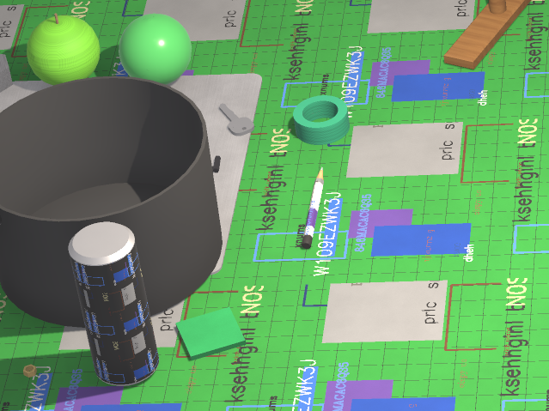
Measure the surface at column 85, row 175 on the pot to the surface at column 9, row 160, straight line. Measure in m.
0.08m.
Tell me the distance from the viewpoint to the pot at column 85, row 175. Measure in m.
2.56m.
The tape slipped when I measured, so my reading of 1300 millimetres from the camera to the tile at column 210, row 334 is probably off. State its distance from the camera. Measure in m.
2.39m.
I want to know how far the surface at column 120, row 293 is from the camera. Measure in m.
2.3m.
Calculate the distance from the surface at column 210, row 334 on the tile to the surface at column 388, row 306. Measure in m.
0.15m.
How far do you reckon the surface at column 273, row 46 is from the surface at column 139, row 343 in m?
0.47m.
